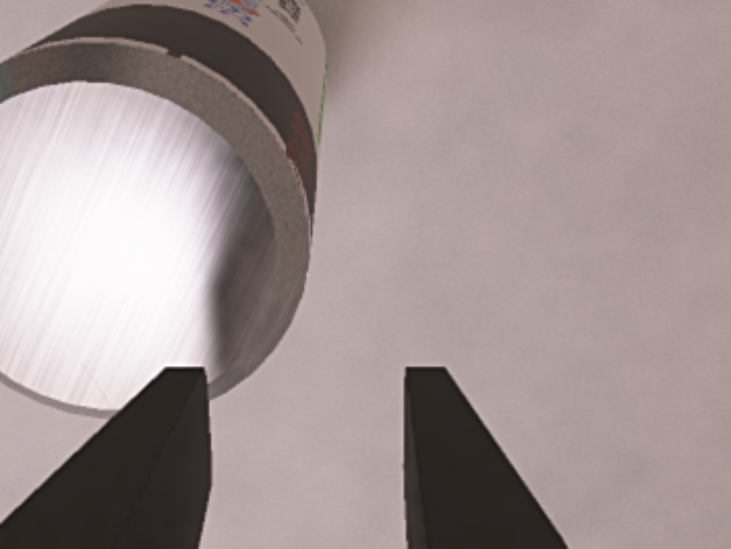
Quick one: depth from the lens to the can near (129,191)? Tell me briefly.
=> Around 0.125 metres.
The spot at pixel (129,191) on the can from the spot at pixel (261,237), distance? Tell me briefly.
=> About 0.017 metres apart.
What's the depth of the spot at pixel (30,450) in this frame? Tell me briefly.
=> 0.294 metres or so.
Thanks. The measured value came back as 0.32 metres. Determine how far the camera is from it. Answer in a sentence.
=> That's 0.32 metres.
